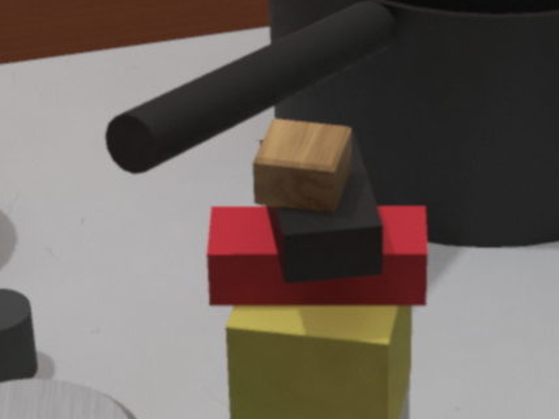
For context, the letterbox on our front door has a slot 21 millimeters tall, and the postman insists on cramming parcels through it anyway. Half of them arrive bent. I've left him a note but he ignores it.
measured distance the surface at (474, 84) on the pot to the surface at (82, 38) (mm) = 471
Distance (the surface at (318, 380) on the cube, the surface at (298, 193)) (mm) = 67
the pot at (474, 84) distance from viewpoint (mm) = 844
